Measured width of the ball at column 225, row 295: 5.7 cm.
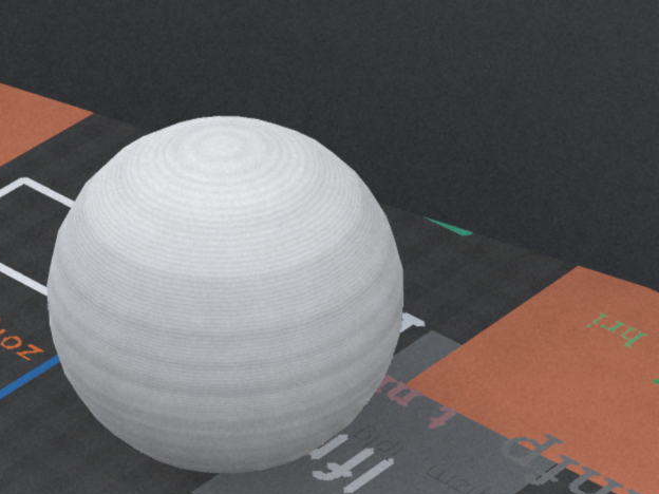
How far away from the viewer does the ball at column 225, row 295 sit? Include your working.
Physical span ≈ 5.7 cm (as stated)
Edge pixels: (48, 294), (401, 294)
Apparent span = 401 - 48 = 353 px
Focal length ≈ 3630 px
Depth = focal length × physical span / apparent span = 3630 × 5.7 / 353 = 58.6 cm
